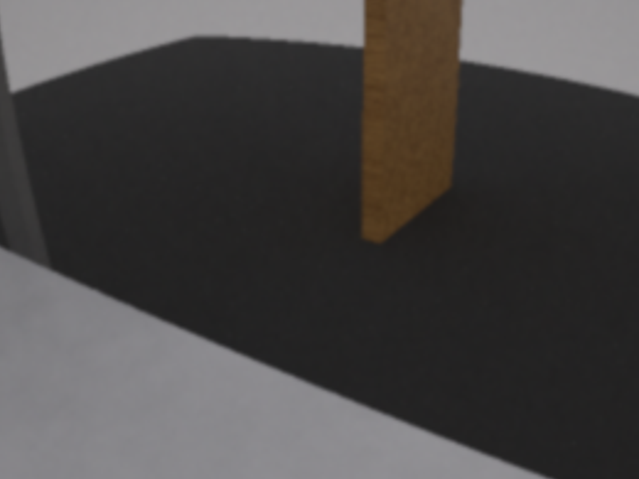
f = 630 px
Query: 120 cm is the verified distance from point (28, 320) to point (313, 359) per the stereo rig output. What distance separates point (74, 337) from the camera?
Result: About 37.8 cm.
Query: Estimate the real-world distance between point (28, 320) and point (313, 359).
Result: 120 cm.
